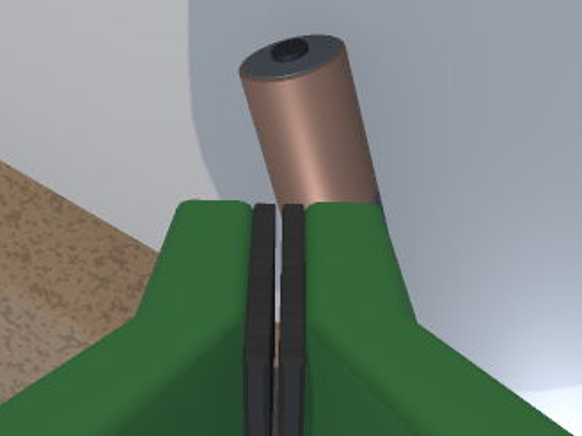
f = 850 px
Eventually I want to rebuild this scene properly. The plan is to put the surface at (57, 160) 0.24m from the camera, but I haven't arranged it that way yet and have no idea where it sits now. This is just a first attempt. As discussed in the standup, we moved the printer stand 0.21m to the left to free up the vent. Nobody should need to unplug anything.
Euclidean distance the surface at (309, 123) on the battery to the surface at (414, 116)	0.02m
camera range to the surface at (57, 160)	0.14m
